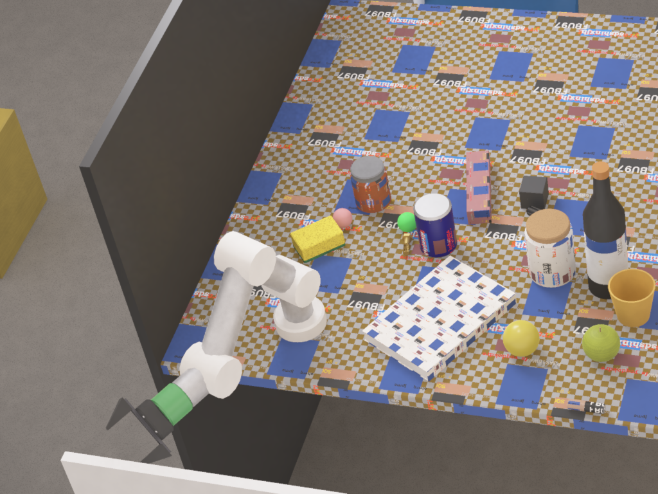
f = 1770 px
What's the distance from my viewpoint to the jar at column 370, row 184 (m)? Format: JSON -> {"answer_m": 3.51}
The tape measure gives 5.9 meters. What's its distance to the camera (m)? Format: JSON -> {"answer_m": 5.9}
